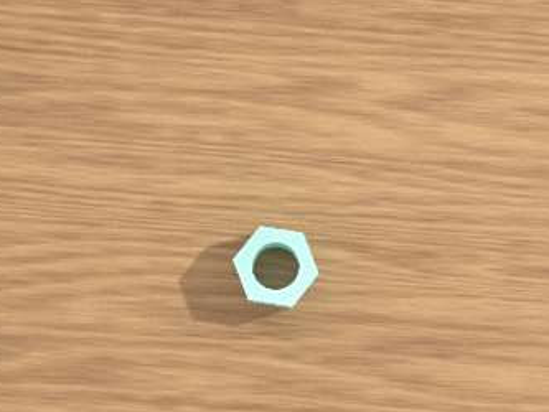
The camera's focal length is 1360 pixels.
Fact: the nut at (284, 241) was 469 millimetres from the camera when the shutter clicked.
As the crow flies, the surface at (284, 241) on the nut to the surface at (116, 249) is 61 millimetres.
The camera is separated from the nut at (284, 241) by 469 millimetres.
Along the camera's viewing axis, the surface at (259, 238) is 469 millimetres out.
